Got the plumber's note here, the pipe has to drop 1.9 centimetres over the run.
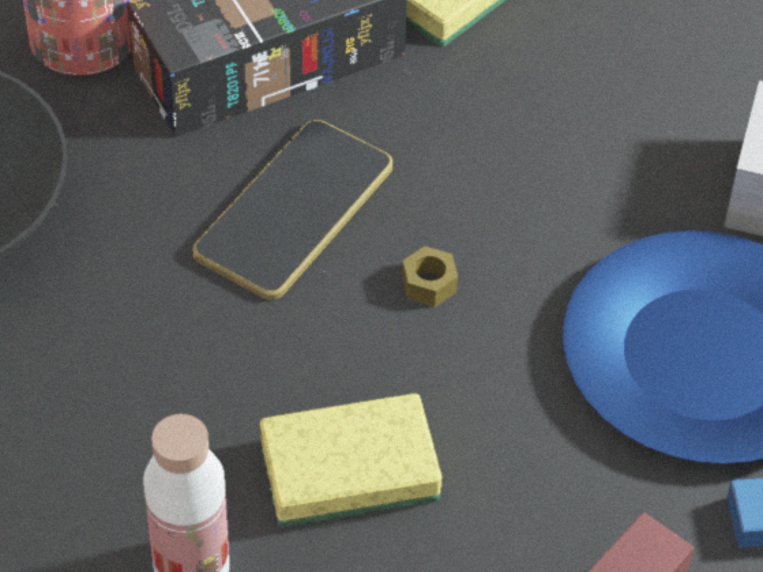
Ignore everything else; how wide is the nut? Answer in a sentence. The width of the nut is 3.5 centimetres.
